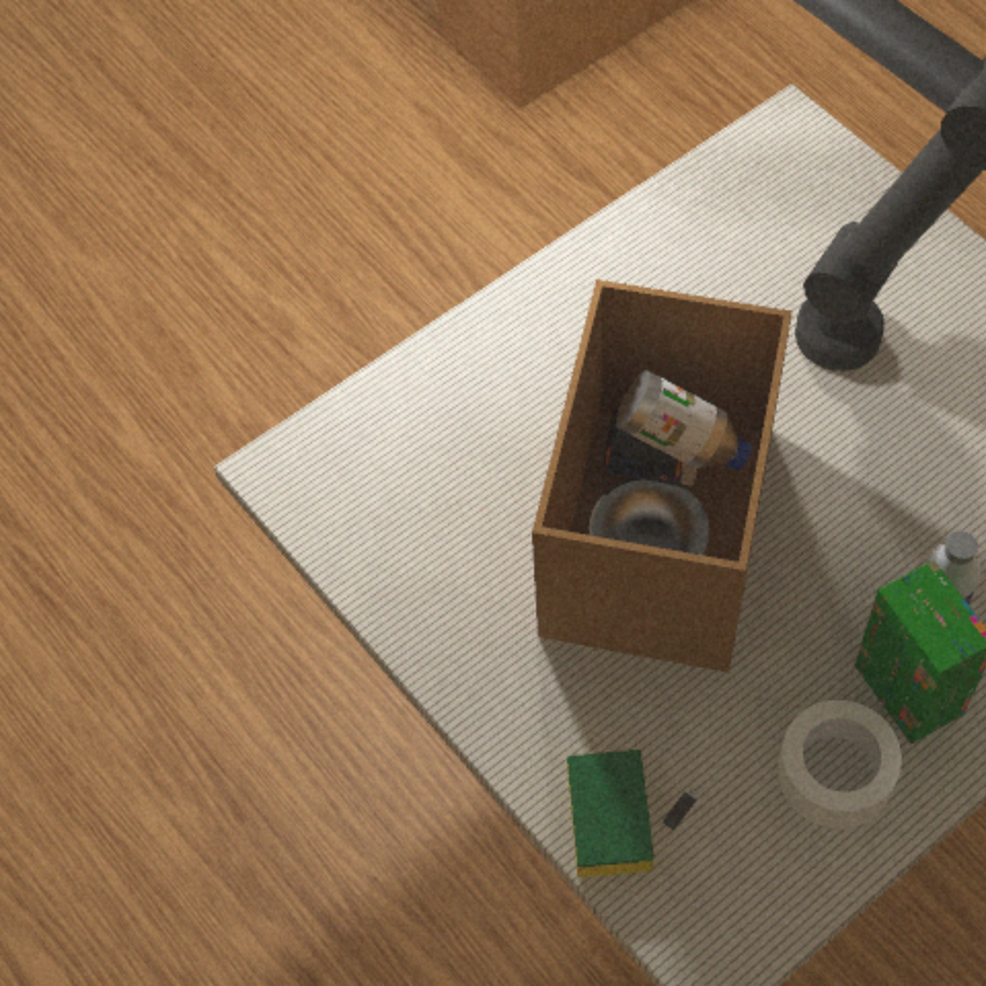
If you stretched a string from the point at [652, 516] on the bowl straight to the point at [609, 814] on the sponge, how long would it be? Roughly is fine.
Roughly 0.4 metres.
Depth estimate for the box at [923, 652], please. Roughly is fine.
Roughly 1.6 metres.
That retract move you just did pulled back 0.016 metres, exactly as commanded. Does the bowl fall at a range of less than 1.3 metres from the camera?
Nope.
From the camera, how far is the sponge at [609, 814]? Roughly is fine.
Roughly 1.7 metres.
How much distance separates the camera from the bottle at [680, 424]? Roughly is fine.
Roughly 1.7 metres.
